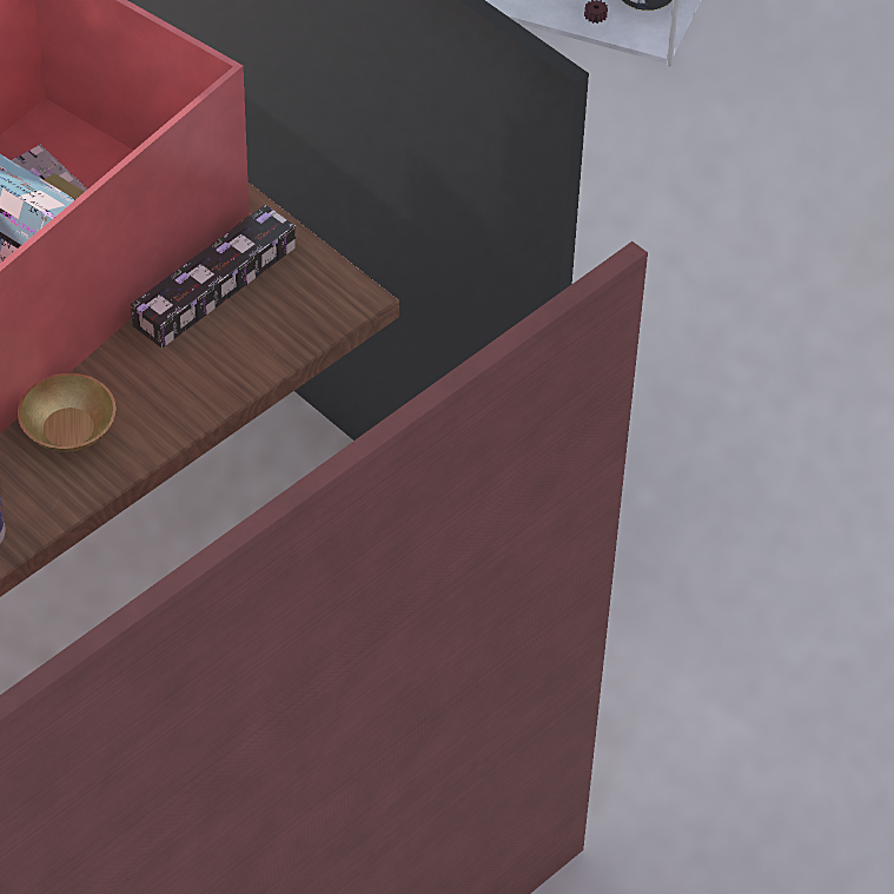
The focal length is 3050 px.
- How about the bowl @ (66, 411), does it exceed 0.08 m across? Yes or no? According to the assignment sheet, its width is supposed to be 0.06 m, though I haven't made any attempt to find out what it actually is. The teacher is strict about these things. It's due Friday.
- Yes
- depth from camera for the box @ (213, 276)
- About 3.19 m
